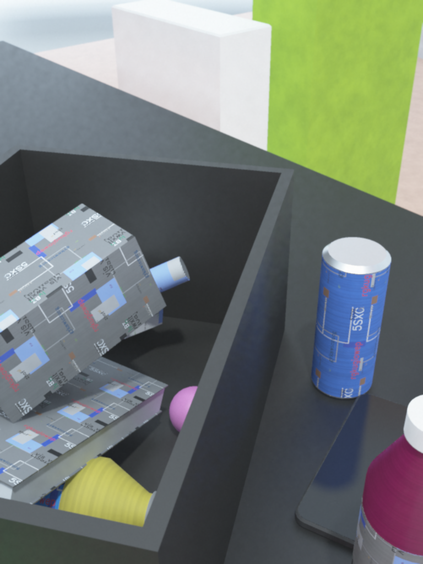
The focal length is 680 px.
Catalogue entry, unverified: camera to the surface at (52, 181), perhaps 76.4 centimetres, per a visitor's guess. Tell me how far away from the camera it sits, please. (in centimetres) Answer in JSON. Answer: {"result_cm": 62.9}
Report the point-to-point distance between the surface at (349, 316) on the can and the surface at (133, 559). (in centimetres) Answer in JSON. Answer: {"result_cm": 30.6}
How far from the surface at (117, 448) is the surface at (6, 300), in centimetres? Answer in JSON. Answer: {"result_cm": 17.7}
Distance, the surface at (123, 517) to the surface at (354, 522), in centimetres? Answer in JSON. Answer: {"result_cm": 16}
